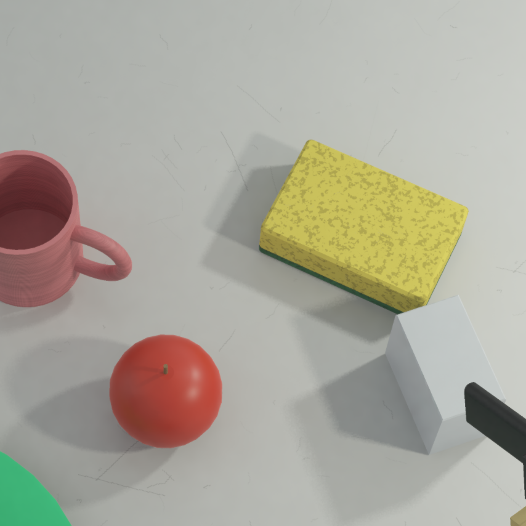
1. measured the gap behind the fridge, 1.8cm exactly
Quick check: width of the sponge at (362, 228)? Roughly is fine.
~8cm
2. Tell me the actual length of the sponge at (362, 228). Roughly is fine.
~11cm
